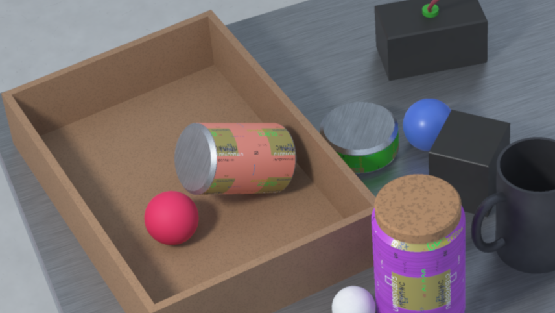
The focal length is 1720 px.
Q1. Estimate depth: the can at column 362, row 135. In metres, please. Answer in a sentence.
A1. The can at column 362, row 135 sits about 1.85 metres away.

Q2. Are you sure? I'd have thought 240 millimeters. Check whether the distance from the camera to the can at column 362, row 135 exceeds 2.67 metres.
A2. Nope

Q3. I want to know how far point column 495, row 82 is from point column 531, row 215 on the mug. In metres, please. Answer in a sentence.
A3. They're about 0.31 metres apart.

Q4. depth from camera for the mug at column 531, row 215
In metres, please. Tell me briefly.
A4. Roughly 1.68 metres from the viewpoint.

